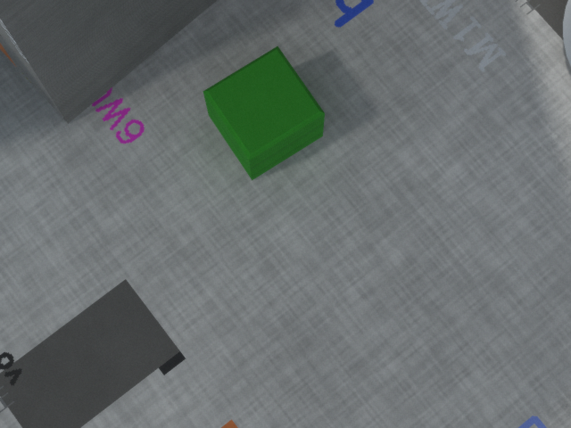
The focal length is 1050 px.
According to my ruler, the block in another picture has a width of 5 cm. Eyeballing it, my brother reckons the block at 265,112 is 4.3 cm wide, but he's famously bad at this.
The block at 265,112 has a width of 3.8 cm.
